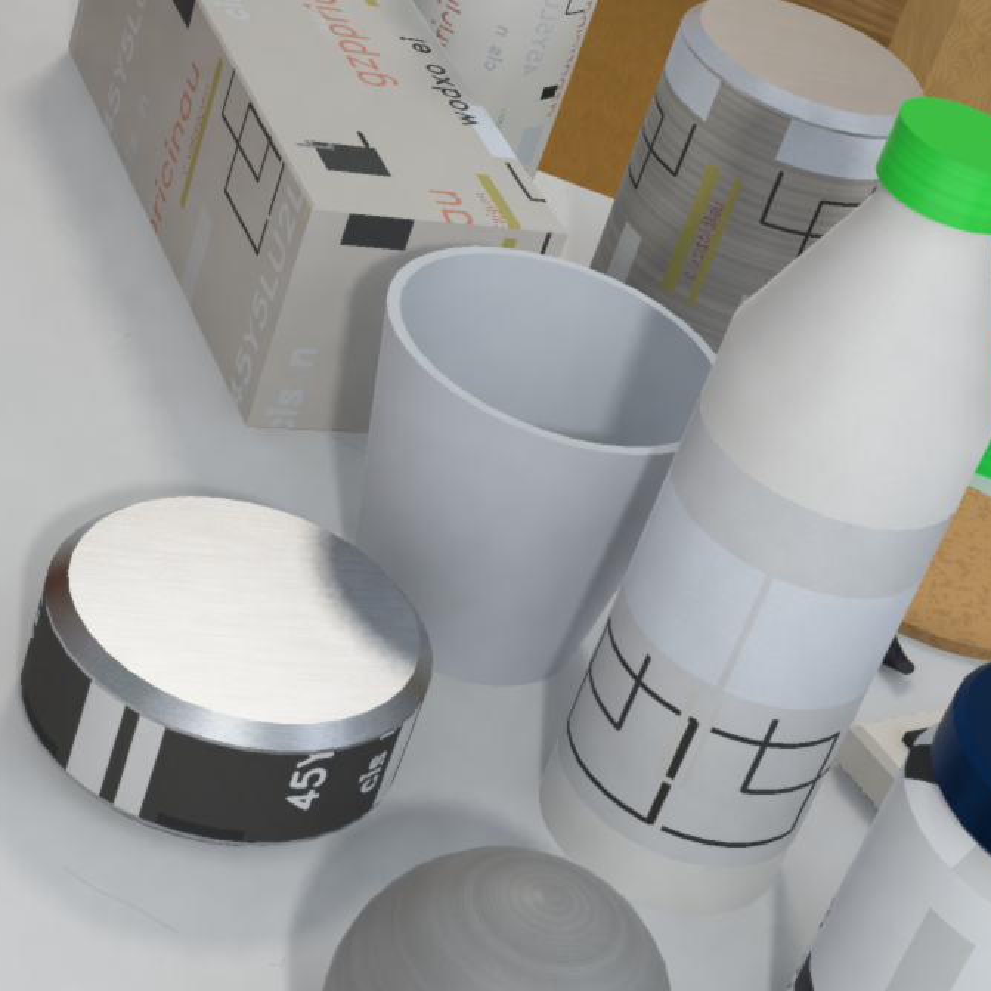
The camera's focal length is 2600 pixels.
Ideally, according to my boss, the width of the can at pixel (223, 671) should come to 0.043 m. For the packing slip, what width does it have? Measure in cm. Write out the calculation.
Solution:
Distance ≈ 55.0 cm
Edges: (34, 622), (414, 722)
Apparent size = √((414 − 34)² + (722 − 622)²) = 393 px
Actual size = distance × apparent size / focal length = 55.0 × 393 / 2600 = 8.3 cm
